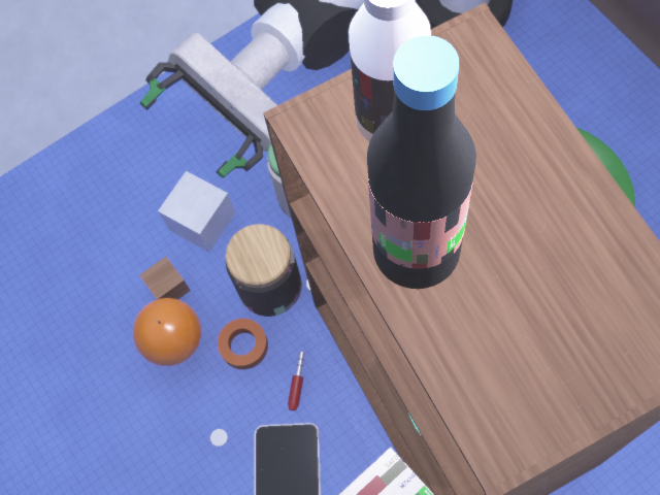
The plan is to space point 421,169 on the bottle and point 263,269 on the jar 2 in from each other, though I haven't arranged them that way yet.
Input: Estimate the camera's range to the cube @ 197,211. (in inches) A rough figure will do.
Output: 44
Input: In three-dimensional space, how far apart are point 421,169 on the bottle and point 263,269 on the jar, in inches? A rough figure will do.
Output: 22
